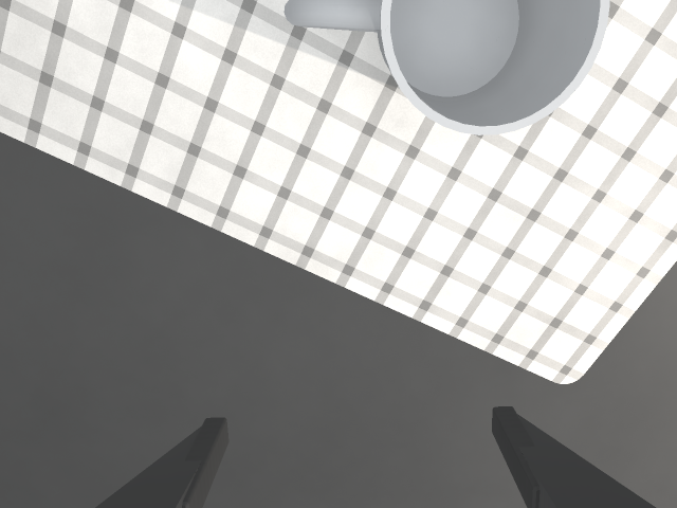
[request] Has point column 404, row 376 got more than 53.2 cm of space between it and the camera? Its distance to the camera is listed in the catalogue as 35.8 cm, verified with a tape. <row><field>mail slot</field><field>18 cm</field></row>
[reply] no
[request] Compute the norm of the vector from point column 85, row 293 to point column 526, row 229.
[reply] 28.8 cm
